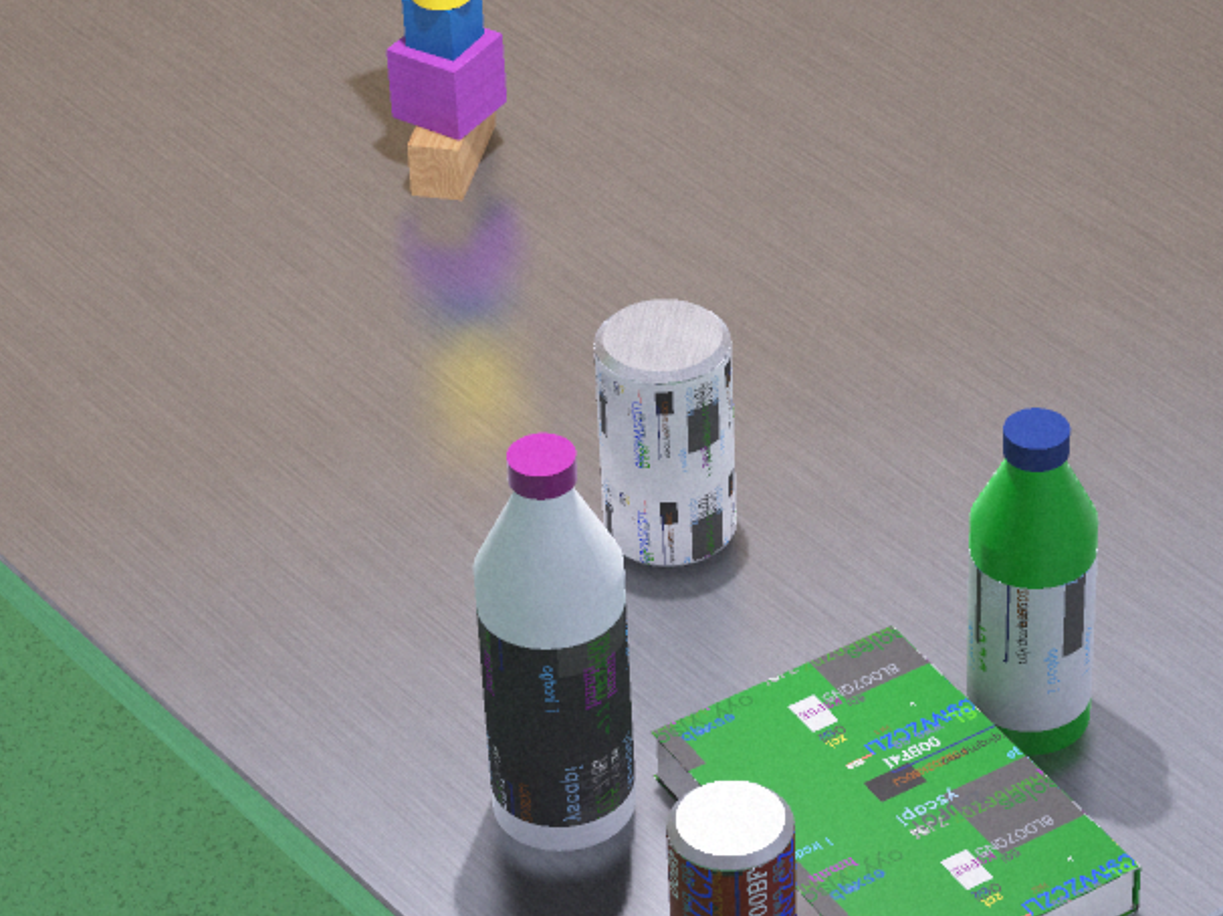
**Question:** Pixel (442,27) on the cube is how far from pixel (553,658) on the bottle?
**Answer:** about 0.55 m

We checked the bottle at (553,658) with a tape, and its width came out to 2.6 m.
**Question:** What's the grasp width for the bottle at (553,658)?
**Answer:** I think there's been a mix-up: it looks like 0.06 m, not 2.6 m.

